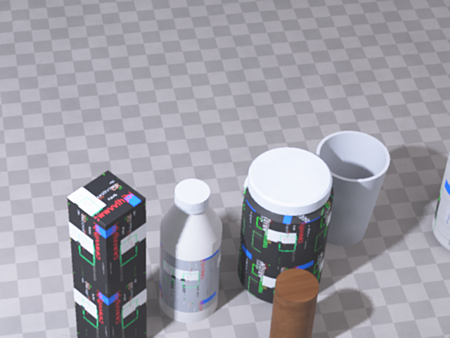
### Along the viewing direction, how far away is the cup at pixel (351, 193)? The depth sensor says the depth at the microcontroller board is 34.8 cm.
Looks like 110 cm.

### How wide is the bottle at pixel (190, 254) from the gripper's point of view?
Close to 5.4 cm.

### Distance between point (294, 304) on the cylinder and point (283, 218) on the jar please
They're about 7.5 cm apart.

